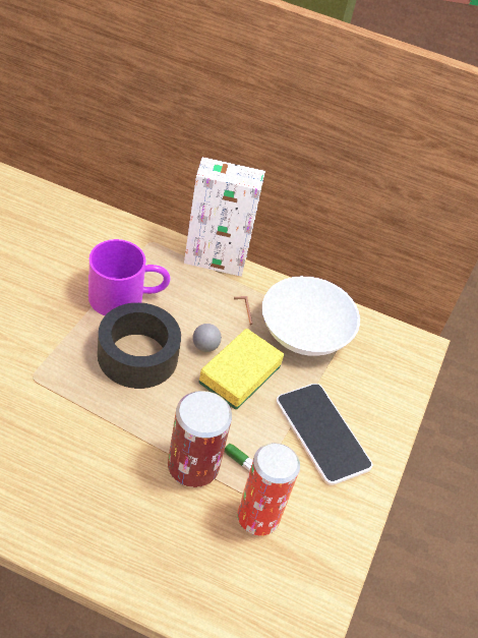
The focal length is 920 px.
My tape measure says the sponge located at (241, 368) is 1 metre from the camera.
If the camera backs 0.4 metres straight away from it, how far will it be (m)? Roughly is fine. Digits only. 1.4
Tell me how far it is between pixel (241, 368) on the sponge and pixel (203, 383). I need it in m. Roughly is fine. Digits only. 0.04
